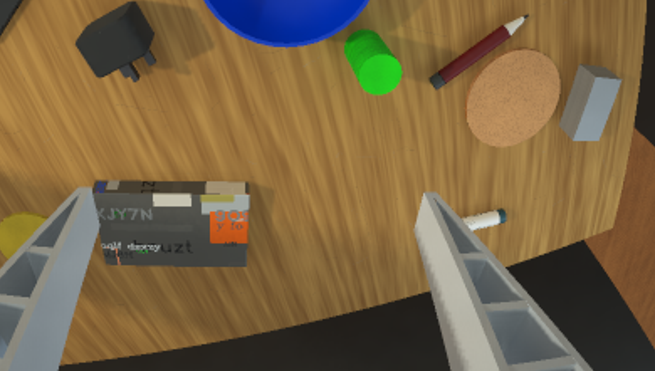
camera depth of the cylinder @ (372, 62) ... 34.5 centimeters
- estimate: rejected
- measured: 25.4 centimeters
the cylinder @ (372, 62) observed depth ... 25.4 centimeters
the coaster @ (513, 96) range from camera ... 32.3 centimeters
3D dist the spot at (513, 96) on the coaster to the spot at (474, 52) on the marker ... 5.1 centimeters
